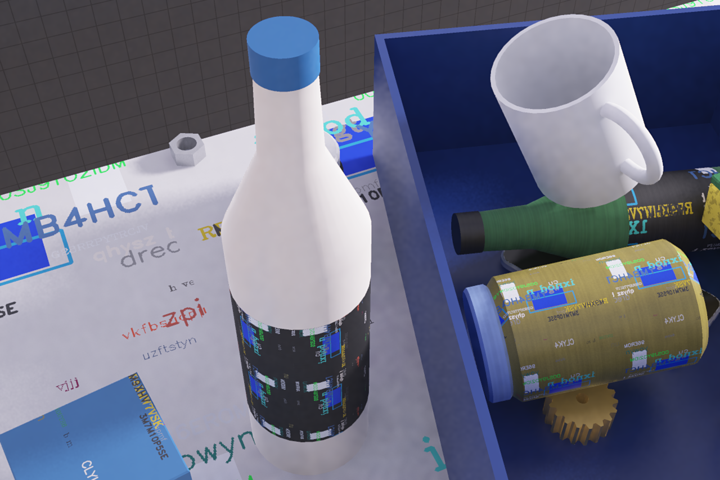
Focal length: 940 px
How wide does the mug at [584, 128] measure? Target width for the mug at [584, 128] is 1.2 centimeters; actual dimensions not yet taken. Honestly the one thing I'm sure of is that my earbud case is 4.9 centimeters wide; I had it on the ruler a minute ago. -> About 8 centimeters
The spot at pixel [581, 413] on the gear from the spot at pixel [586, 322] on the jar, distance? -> About 7.5 centimeters
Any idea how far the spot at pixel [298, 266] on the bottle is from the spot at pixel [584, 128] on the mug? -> About 23.2 centimeters
